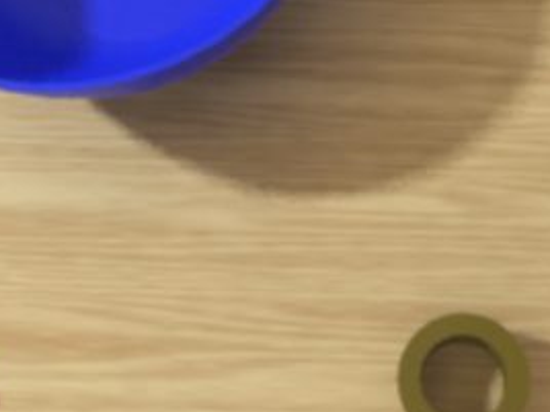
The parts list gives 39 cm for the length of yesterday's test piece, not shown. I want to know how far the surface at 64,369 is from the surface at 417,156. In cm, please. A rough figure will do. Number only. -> 16
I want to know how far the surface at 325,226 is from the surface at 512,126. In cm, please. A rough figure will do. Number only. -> 9
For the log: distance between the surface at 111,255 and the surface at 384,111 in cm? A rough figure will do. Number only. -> 13
